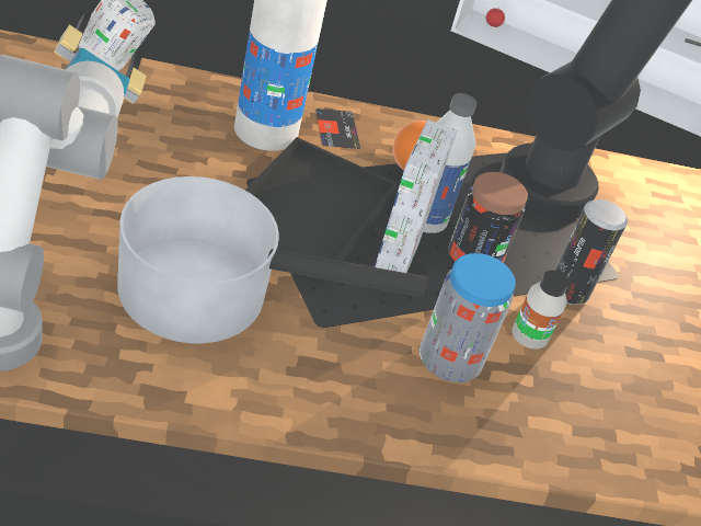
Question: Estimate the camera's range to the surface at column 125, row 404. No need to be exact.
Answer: 1.06 m

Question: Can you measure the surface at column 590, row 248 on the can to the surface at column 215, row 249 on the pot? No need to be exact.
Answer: 0.44 m

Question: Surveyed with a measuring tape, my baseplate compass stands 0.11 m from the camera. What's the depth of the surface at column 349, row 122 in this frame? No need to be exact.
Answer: 1.49 m

